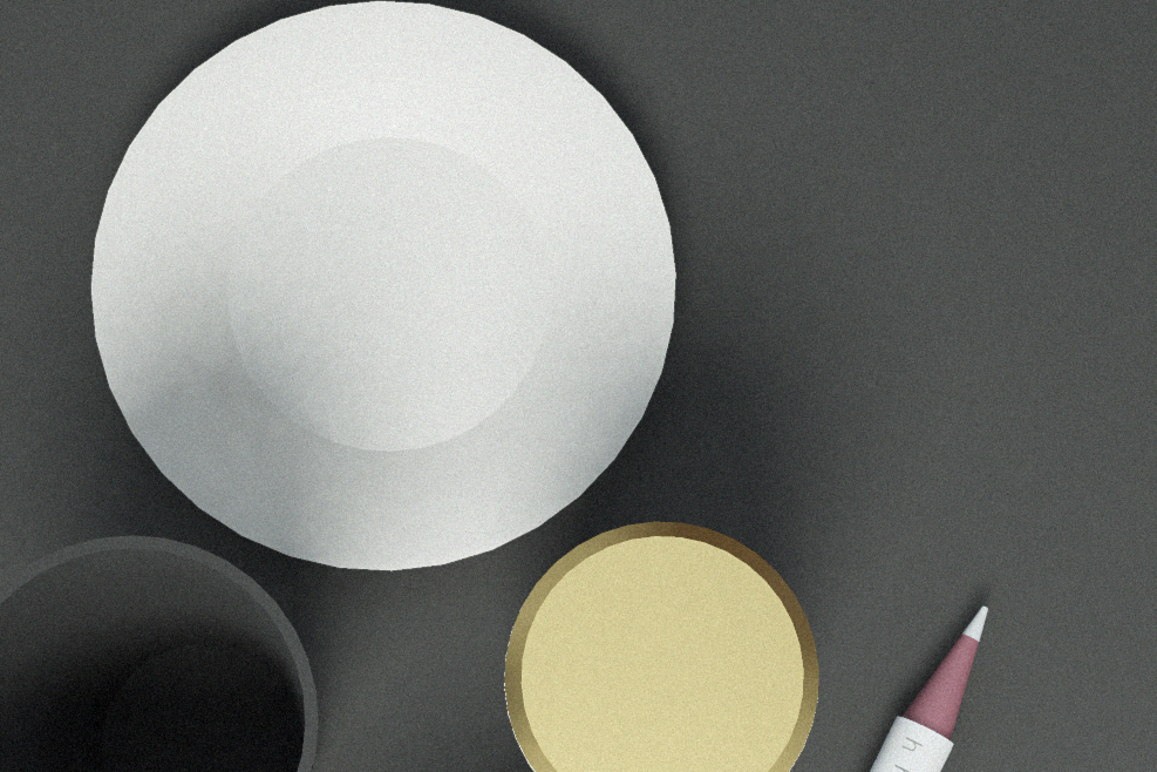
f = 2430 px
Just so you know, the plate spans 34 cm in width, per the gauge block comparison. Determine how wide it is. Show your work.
Actual span = 34.0 cm (as stated)
There's nothing to calculate: the width is 34.0 cm.
